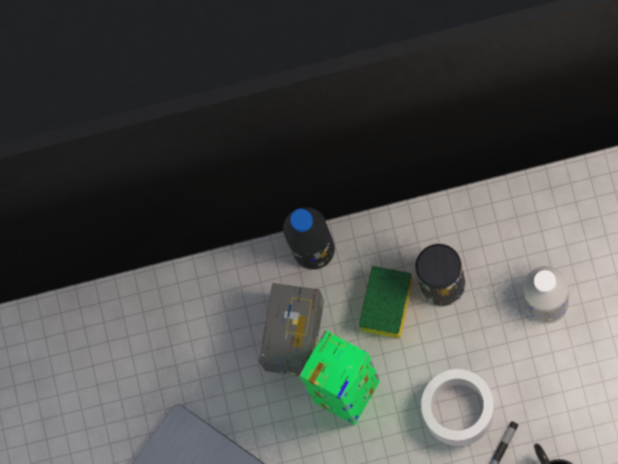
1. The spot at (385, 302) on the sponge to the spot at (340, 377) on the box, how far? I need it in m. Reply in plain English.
From the spot at (385, 302) on the sponge to the spot at (340, 377) on the box it is 0.22 m.
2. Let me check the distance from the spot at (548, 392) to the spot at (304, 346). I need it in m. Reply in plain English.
In the real scene, the spot at (548, 392) and the spot at (304, 346) are separated by 0.36 m, point to point.
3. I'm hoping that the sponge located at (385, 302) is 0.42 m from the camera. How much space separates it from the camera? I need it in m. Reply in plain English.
The camera is separated from the sponge located at (385, 302) by 4.05 m.
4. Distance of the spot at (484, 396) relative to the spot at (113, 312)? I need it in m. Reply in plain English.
The distance from the spot at (113, 312) to the spot at (484, 396) is 0.57 m.
